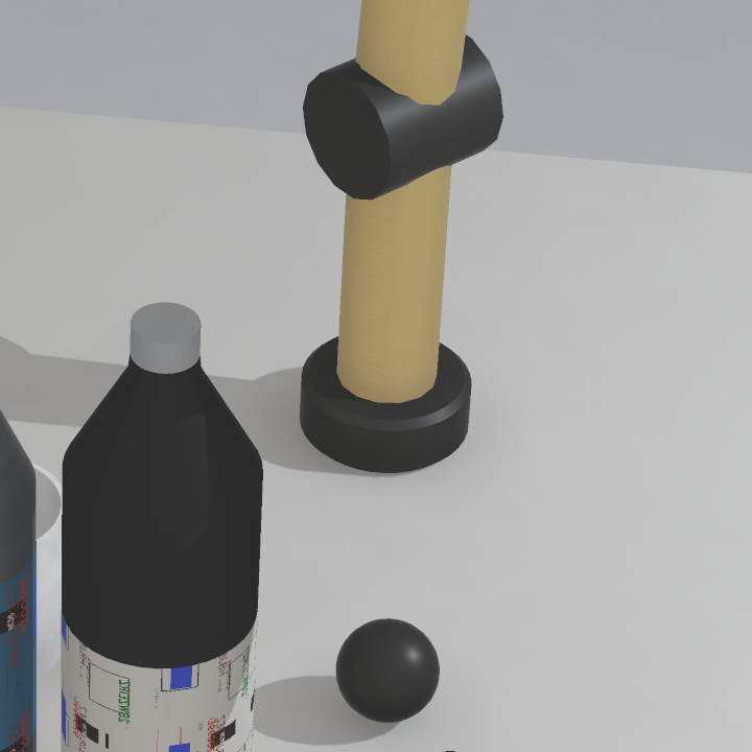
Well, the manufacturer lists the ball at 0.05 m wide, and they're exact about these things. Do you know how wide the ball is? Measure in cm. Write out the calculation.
Actual size ~ 5.0 cm (your figure)
Answer: 5.0 cm
